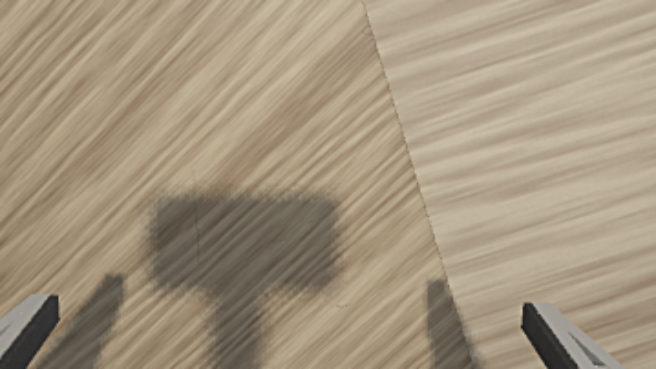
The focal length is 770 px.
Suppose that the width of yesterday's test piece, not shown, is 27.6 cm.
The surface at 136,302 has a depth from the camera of 30.1 cm.
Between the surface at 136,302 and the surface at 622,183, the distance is 19.4 cm.
